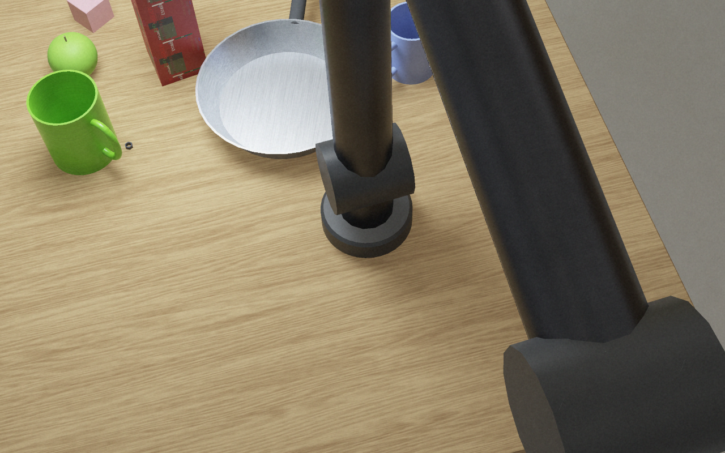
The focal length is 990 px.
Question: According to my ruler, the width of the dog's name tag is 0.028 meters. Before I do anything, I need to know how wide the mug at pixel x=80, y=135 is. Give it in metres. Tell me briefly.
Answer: Edge to edge, the mug at pixel x=80, y=135 spans 0.1 meters.

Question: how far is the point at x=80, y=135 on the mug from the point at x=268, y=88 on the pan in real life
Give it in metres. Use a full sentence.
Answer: As the crow flies, the point at x=268, y=88 on the pan to the point at x=80, y=135 on the mug is 0.3 meters.

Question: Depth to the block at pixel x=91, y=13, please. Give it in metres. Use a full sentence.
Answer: The camera sees the block at pixel x=91, y=13 at a depth of 1.4 meters.

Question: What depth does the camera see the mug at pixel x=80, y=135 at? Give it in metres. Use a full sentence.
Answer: The distance between the lens and the mug at pixel x=80, y=135 is 1.3 meters.

